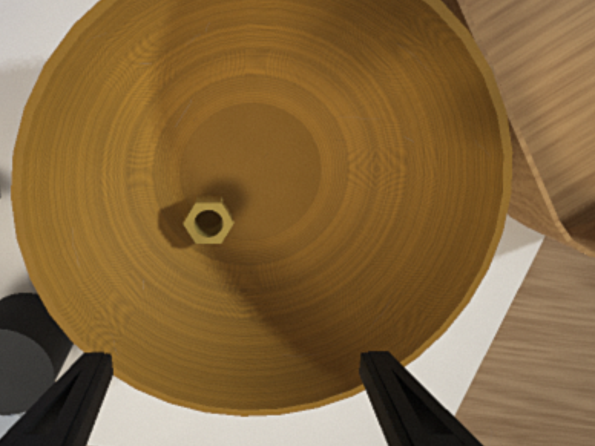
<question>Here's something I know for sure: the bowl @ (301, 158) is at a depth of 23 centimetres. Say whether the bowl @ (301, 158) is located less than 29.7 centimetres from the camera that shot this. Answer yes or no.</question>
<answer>yes</answer>
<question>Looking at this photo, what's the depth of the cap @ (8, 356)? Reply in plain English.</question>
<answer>The cap @ (8, 356) sits 20 centimetres from the camera.</answer>
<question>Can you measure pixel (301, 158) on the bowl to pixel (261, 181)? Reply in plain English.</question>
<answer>The vector from pixel (301, 158) on the bowl to pixel (261, 181) has a length of 2.9 centimetres.</answer>
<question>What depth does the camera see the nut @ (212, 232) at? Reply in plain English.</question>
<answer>The distance between the lens and the nut @ (212, 232) is 22.5 centimetres.</answer>
